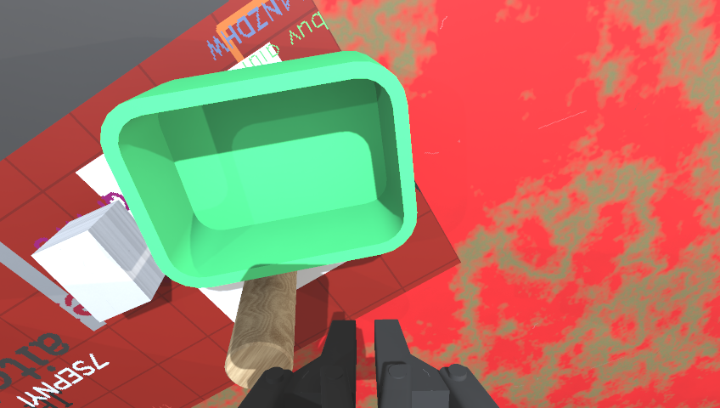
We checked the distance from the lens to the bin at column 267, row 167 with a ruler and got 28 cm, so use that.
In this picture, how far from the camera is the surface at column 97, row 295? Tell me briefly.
The depth is 26.3 cm.

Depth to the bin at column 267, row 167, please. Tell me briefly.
That's 28 cm.

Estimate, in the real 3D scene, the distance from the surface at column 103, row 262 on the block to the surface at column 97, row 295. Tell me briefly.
Straight line: 2.9 cm.

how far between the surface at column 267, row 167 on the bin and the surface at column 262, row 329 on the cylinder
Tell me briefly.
It comes to 11.6 cm.

